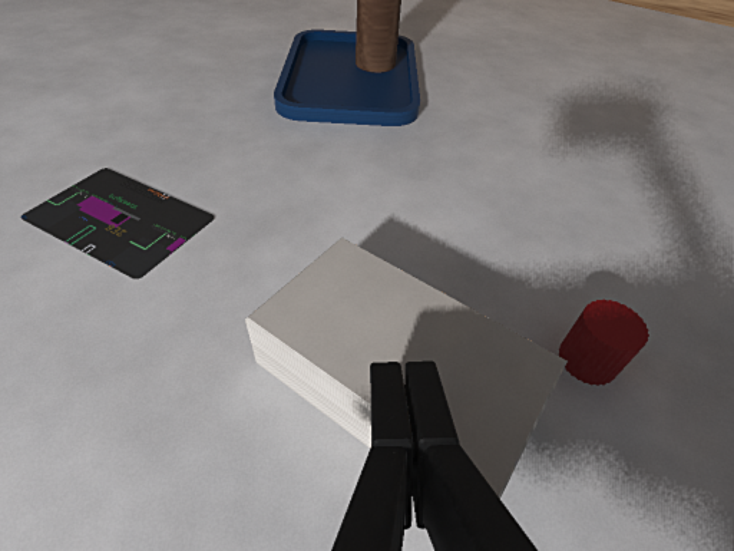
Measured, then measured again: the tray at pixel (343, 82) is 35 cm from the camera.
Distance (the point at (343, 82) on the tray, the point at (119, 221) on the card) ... 20.5 cm.
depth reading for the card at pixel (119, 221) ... 23.2 cm.
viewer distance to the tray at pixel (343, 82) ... 35 cm.
